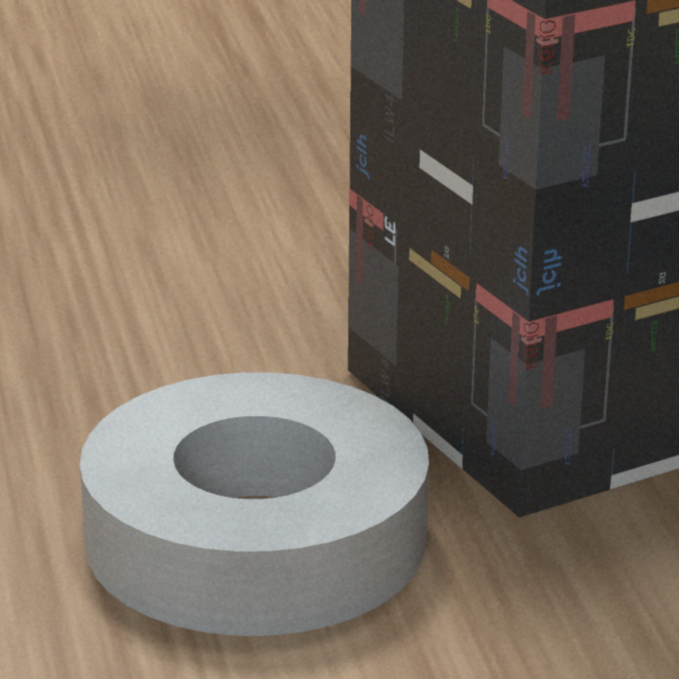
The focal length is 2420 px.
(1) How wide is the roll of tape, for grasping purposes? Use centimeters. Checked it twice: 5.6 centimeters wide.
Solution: The physical width of the roll of tape comes out to 5.6 centimeters.
